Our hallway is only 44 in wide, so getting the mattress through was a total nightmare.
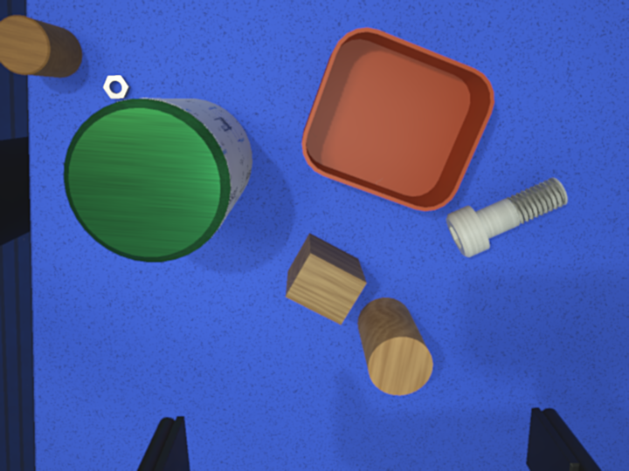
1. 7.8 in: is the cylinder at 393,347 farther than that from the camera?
yes
